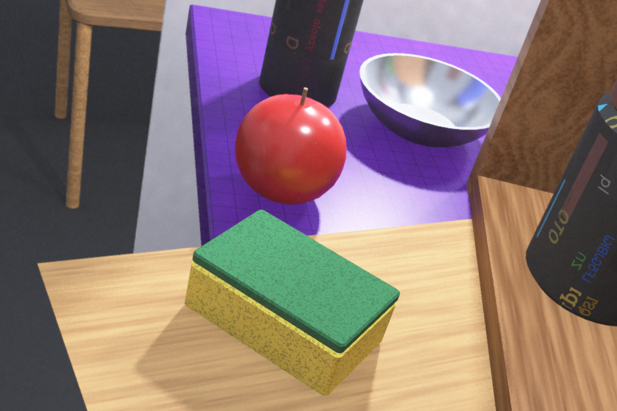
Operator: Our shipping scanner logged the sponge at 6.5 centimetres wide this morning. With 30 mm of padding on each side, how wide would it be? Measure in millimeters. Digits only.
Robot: 125
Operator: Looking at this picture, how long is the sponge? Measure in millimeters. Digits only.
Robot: 97
